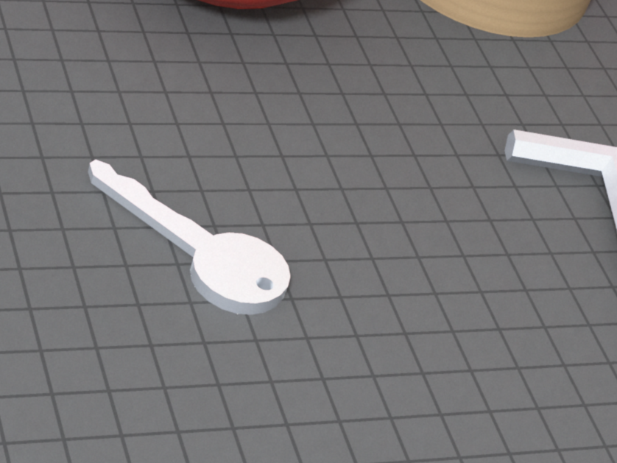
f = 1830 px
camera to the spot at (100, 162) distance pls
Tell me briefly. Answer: About 40.8 centimeters from the camera.
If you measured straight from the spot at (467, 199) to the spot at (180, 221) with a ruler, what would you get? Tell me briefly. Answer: Straight line: 7.6 centimeters.
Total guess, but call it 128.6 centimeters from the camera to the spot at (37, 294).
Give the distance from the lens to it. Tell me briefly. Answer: Its depth is about 37.8 centimeters.
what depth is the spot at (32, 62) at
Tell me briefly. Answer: About 43.3 centimeters from the camera.
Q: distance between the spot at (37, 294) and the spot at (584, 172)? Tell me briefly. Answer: Looks like 14.9 centimeters.
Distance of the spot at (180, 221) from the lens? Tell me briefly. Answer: It's about 40.1 centimeters away.
